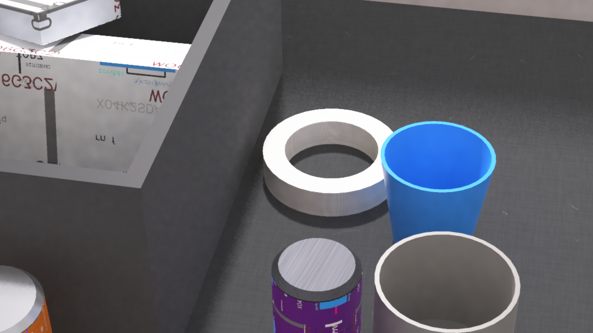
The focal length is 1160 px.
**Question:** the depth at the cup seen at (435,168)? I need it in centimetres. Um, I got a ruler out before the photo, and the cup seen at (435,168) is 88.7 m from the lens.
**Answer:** That 88.7 m doesn't fit this picture. I'd estimate 88.7 cm.

